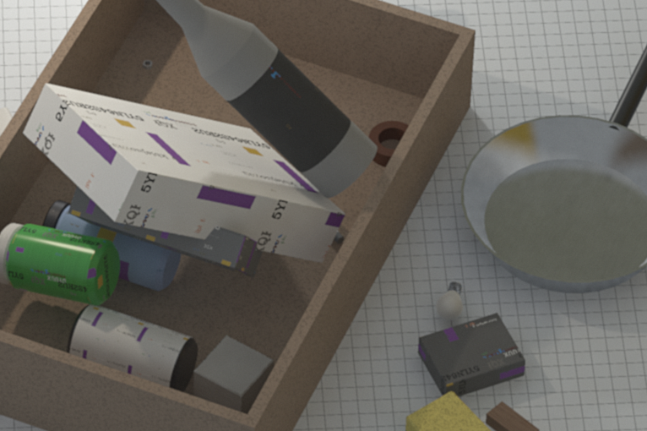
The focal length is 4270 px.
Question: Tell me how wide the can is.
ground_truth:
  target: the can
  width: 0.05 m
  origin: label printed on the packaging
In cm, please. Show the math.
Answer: Real size ~ 5.0 cm, as given
So the width is 5.0 cm.
